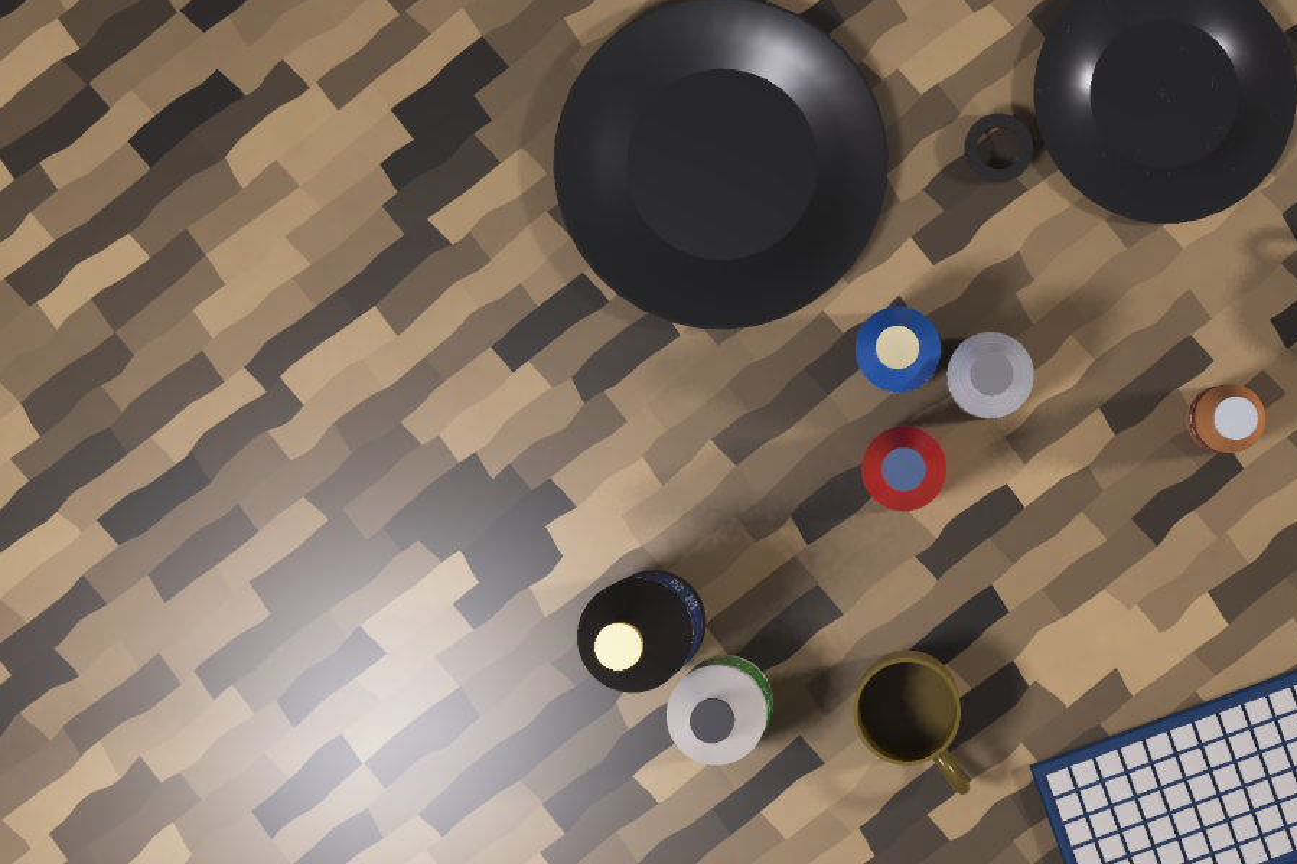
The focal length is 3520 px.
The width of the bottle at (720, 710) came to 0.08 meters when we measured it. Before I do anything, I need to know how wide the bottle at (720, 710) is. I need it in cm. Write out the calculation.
Real span ≈ 8.0 cm (from the question)
So the width is 8.0 cm.
